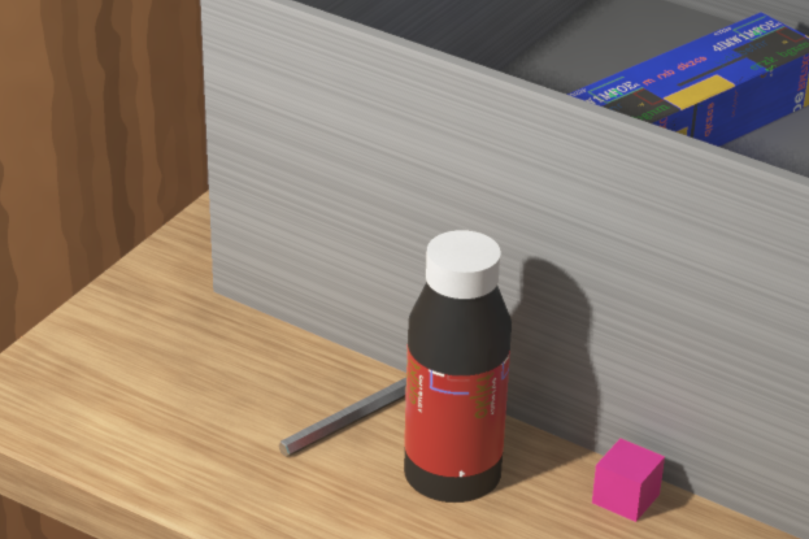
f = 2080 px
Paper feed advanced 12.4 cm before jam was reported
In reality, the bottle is 4.2 cm wide.
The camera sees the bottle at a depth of 85.7 cm.
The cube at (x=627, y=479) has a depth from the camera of 88.6 cm.
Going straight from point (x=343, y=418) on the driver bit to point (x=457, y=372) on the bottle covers 9.5 cm.
